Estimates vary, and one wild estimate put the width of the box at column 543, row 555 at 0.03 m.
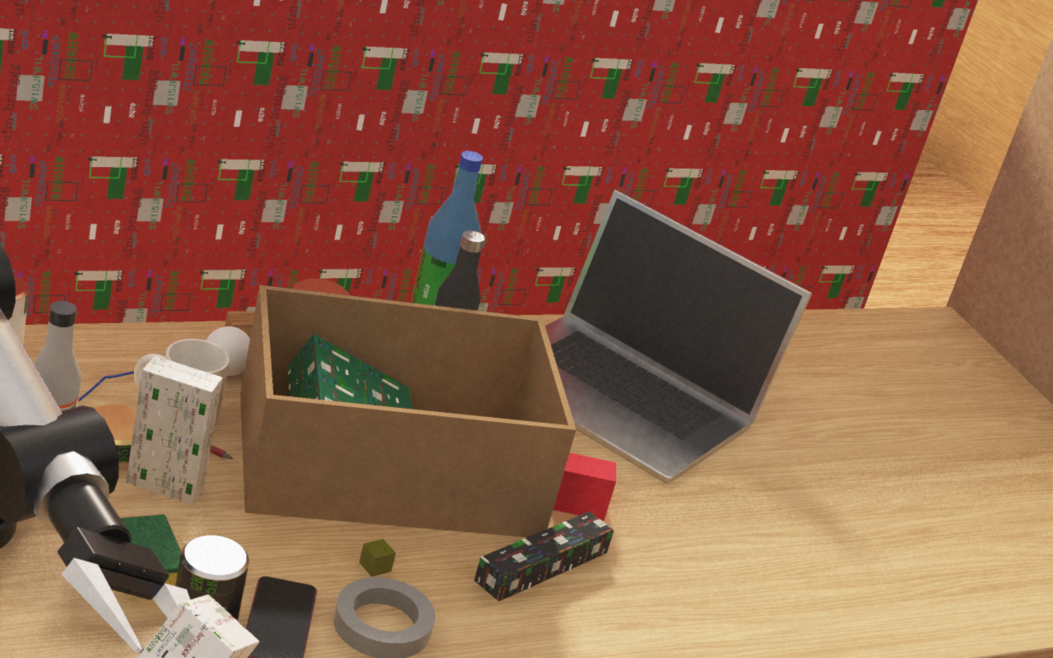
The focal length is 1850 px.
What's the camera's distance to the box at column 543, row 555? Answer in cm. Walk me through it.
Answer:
Physical span ≈ 5.6 cm
Edges: (534, 534), (553, 576)
Span in pixels = √((553 - 534)² + (576 - 534)²) = 46 px
Depth = focal length · physical span / span in pixels = 1850 · 5.6 / 46 = 225.2 cm
